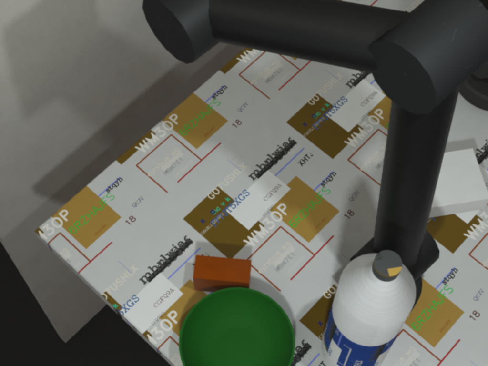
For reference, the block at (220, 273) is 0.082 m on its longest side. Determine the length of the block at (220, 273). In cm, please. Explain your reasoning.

Actual size = 8.2 cm, as given
So the length is 8.2 cm.
